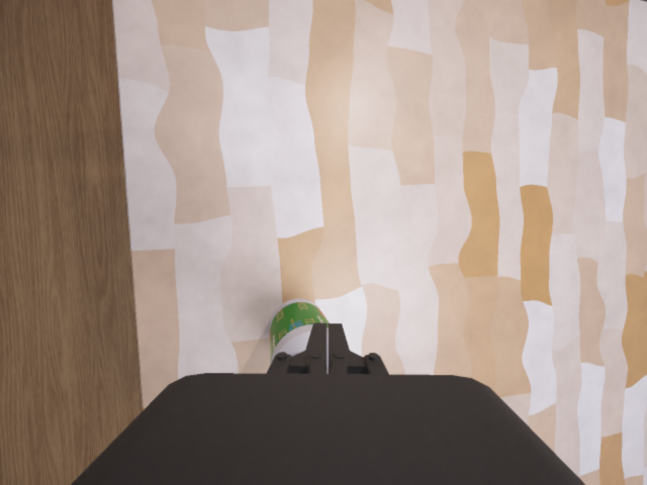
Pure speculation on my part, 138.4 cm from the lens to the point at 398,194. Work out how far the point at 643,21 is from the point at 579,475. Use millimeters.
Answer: 735 mm.
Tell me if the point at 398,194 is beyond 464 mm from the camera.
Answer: No.
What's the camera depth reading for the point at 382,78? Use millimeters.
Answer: 304 mm.
